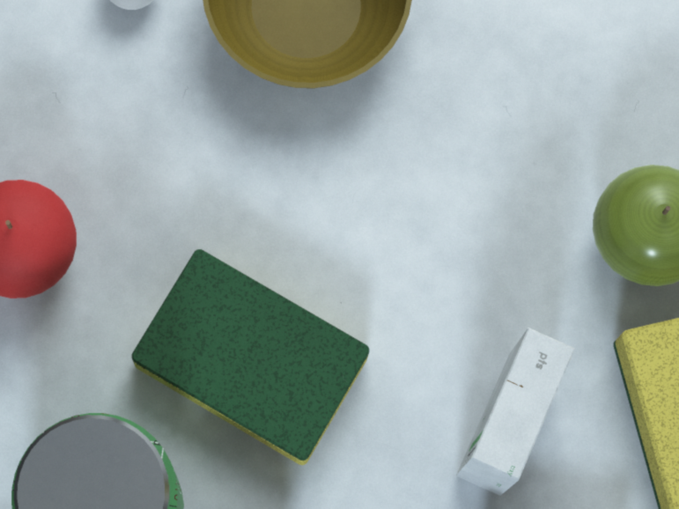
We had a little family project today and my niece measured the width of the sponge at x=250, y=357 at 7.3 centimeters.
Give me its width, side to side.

7.3 centimeters

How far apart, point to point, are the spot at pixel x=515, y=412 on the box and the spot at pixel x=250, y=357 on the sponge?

about 15 centimeters

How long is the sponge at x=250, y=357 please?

about 11 centimeters

